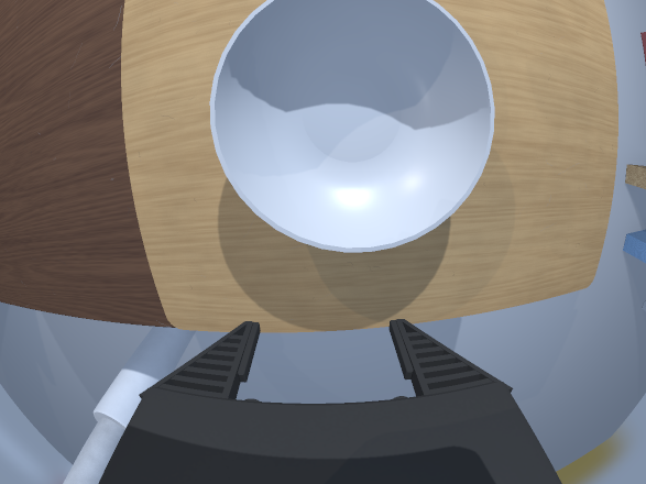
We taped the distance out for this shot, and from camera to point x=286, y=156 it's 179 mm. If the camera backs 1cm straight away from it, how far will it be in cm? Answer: 18.9
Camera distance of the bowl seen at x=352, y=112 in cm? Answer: 17.4
